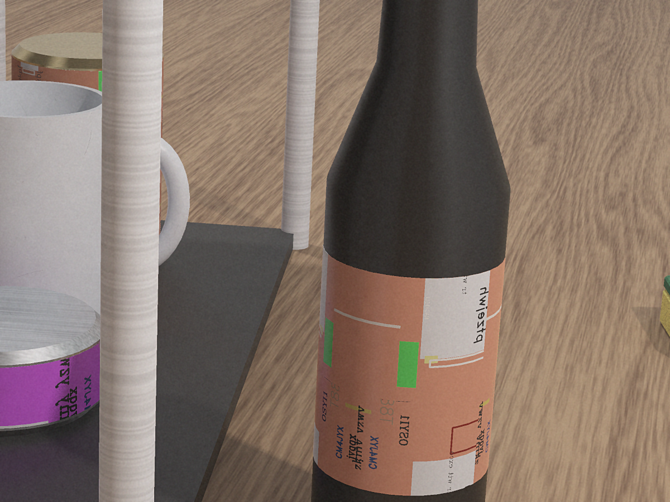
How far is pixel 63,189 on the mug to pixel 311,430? roughly 0.156 m
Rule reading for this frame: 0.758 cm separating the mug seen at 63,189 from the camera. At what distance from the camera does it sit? It looks closer to 0.758 m, so I'd double-check that 0.758 cm.
